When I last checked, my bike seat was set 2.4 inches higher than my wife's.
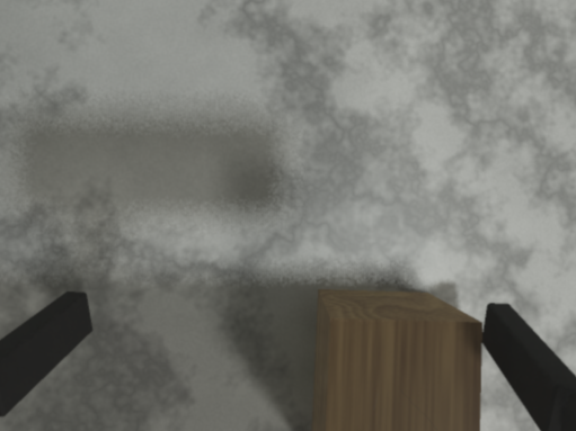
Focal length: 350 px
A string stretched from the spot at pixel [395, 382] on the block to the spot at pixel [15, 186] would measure 4.6 inches.
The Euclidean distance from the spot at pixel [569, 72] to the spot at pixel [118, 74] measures 5.7 inches.
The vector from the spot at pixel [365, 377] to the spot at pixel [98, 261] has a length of 3.2 inches.
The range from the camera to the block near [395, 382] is 3.1 inches.
